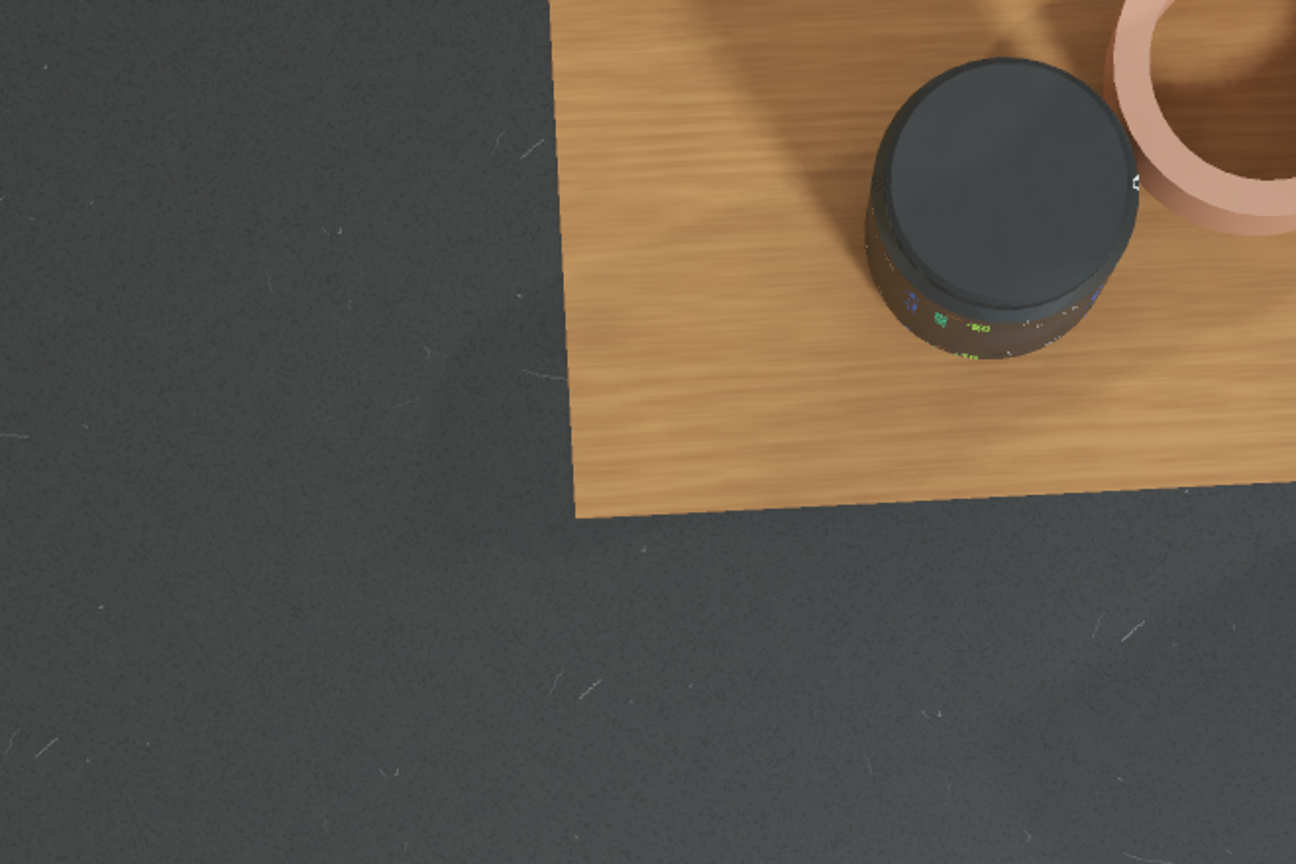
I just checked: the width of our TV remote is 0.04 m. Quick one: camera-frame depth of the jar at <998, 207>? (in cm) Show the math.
Real span ≈ 7.9 cm
Edge pixels: (872, 183), (1130, 235)
Apparent span = sqrt((1130 - 872)^2 + (235 - 183)^2) = 263 px
Focal length ≈ 4890 px
Depth = focal length * real span / apparent span = 4890 * 7.9 / 263 = 146.9 cm
